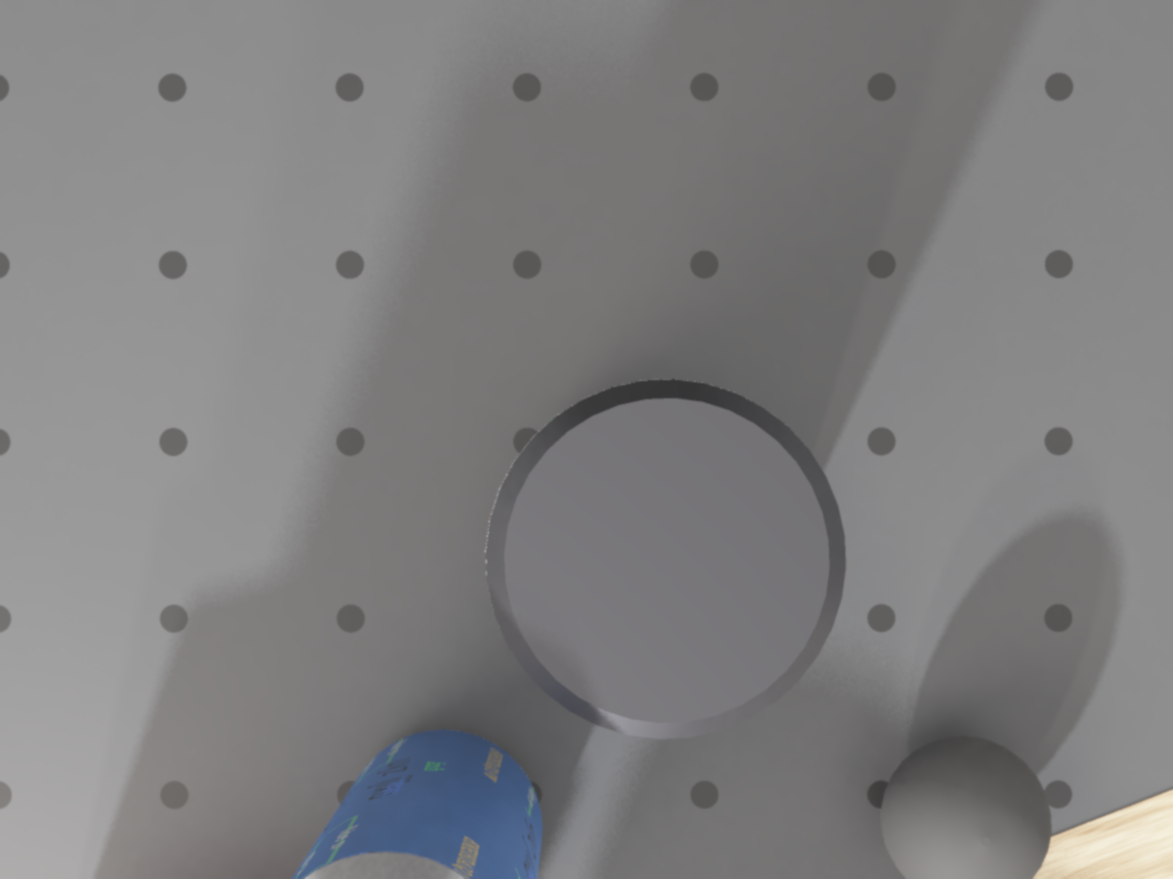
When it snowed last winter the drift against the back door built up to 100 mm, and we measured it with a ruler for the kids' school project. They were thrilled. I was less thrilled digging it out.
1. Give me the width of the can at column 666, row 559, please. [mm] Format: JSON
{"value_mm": 73}
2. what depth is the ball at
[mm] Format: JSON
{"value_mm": 398}
